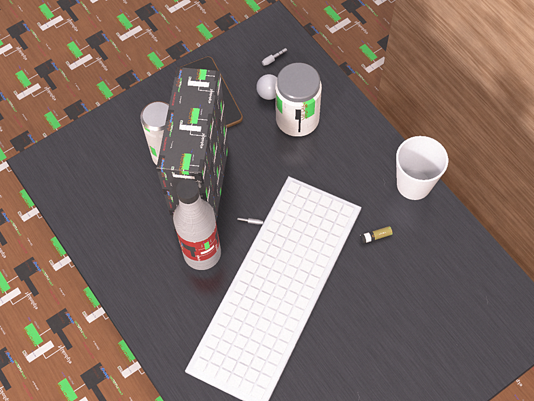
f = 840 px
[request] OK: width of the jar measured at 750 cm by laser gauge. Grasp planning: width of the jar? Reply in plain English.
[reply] Roughly 7.2 cm. The 750 cm figure must have the wrong number or unit.
